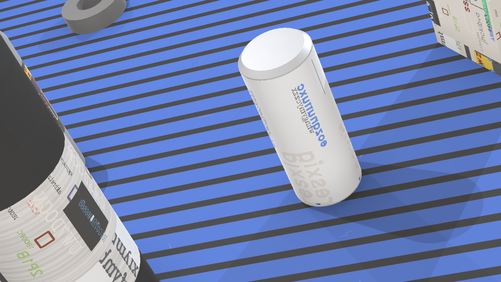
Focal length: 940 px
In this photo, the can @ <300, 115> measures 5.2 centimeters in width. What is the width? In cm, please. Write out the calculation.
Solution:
Real span ≈ 5.2 cm (from the question)
Answer: 5.2 cm
